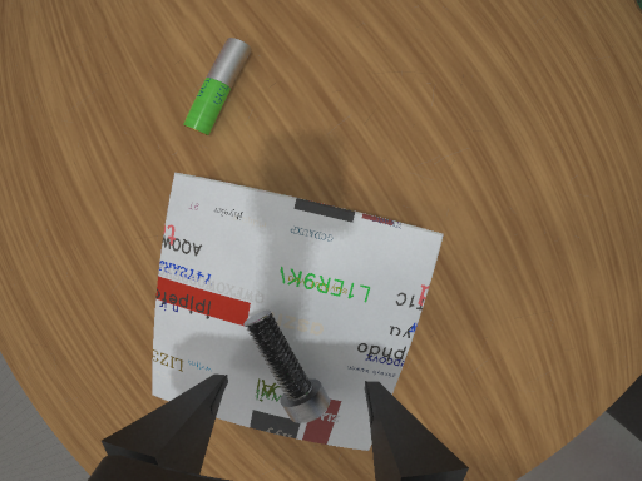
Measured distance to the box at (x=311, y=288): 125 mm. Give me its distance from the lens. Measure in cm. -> 12.5
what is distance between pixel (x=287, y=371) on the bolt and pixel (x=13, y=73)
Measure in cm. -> 30.2
